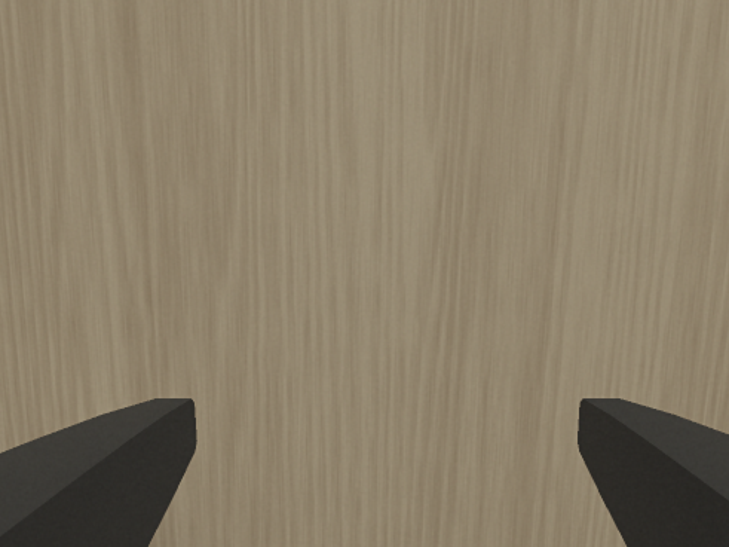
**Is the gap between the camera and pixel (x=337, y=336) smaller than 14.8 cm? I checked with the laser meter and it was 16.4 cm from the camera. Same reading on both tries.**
No.

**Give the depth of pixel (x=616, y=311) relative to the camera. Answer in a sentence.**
The camera sees pixel (x=616, y=311) at a depth of 16 cm.

